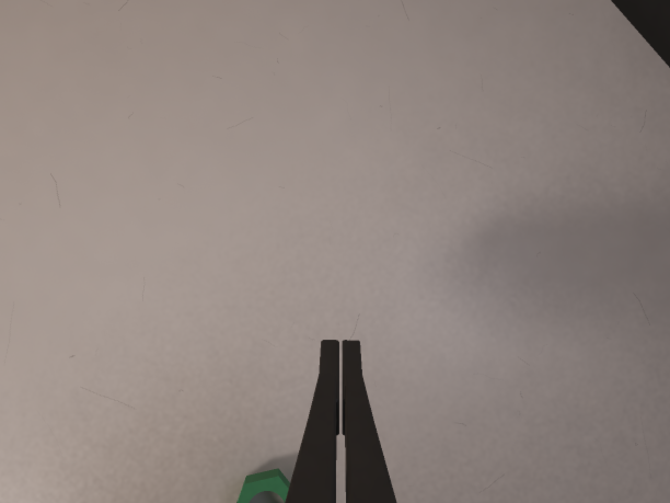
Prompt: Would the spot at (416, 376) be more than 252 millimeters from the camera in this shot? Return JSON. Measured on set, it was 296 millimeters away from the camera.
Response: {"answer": true}

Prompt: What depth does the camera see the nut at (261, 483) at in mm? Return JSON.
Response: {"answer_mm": 252}

